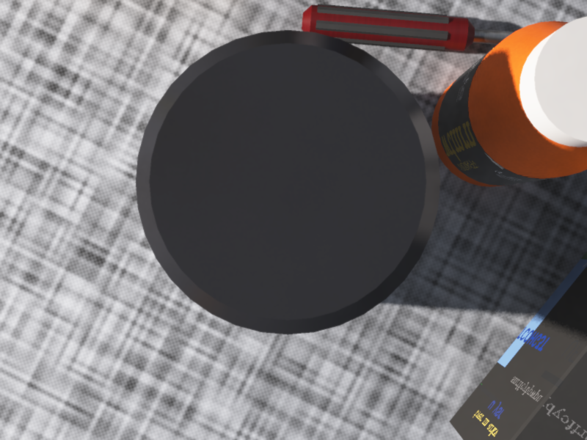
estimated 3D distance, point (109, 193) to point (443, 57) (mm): 132
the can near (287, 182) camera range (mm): 206
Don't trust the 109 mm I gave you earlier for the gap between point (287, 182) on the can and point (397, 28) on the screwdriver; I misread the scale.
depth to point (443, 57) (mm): 316
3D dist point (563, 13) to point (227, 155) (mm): 170
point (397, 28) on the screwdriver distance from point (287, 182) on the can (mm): 120
